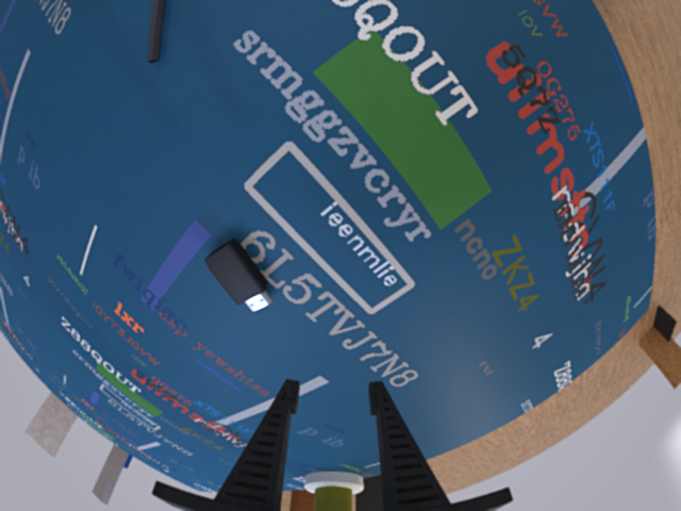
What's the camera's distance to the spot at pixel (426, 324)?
roughly 0.167 m
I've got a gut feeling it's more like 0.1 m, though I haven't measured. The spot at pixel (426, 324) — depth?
roughly 0.167 m
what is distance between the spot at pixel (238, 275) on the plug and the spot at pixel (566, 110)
roughly 0.214 m
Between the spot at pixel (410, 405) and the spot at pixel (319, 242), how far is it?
roughly 0.174 m
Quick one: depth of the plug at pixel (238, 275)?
roughly 0.139 m
